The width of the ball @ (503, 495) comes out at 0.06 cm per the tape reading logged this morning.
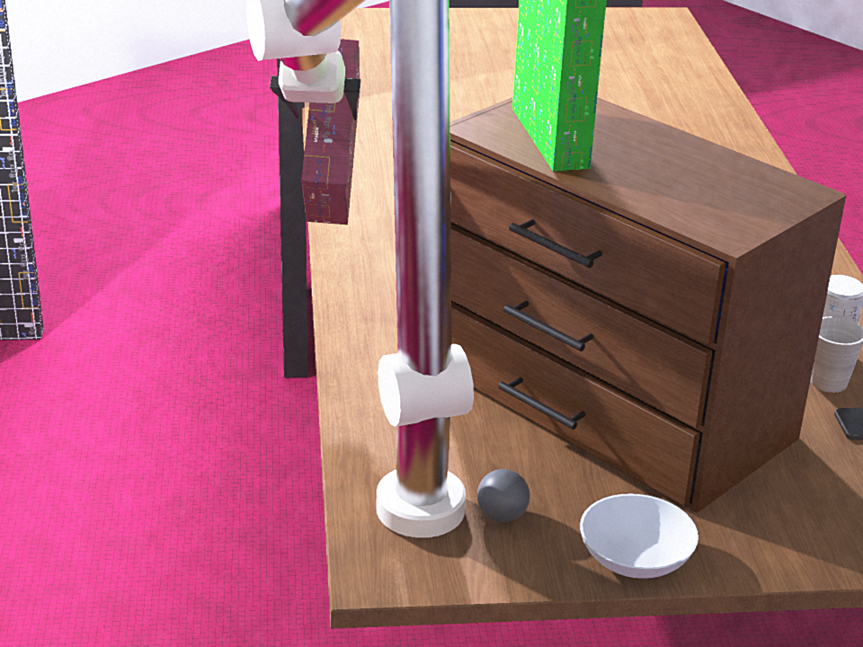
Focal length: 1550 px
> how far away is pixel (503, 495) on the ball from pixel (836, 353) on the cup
Roughly 0.58 m
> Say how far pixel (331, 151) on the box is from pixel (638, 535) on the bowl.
Roughly 0.65 m
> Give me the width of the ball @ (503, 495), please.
It looks closer to 0.06 m, so I'd double-check that 0.06 cm.
